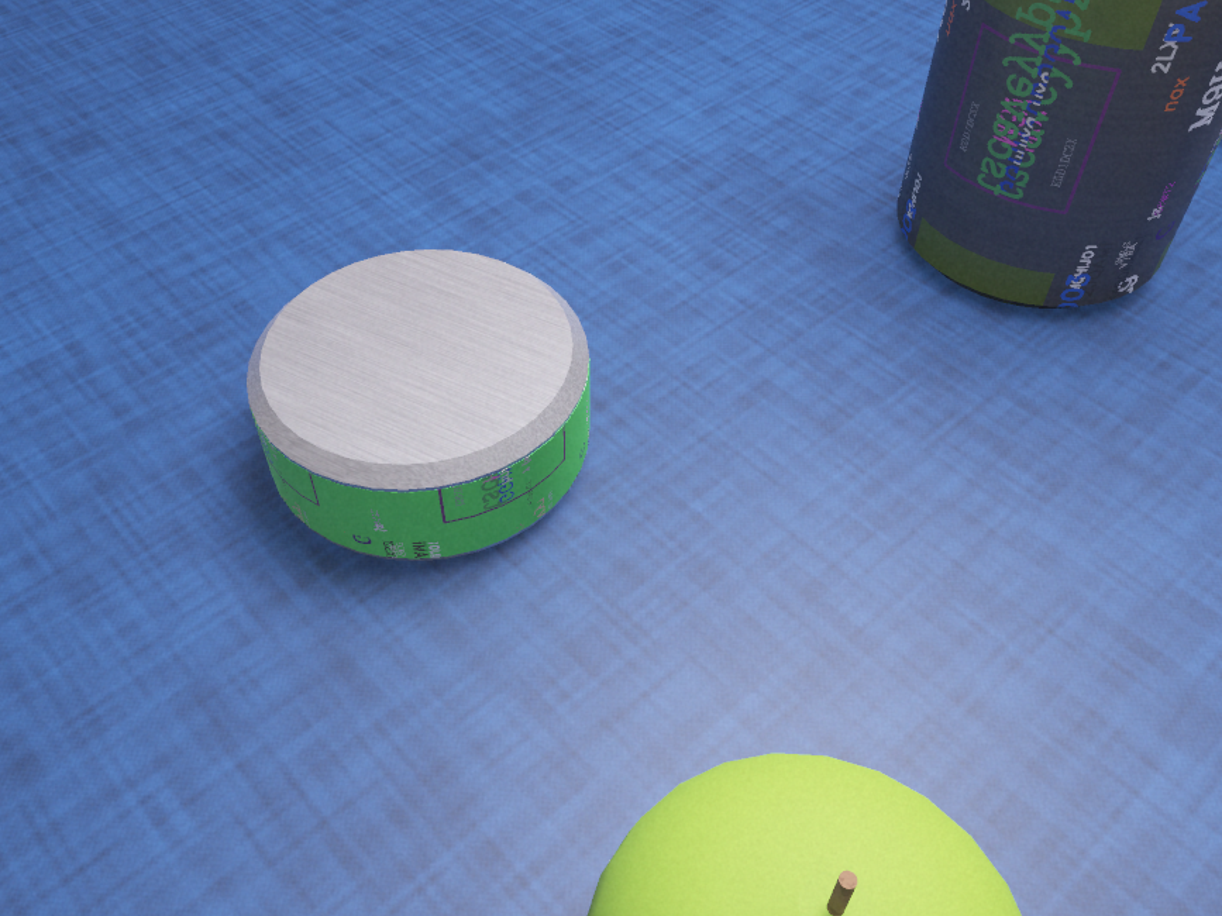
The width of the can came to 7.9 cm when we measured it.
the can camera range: 26.2 cm
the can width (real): 7.9 cm
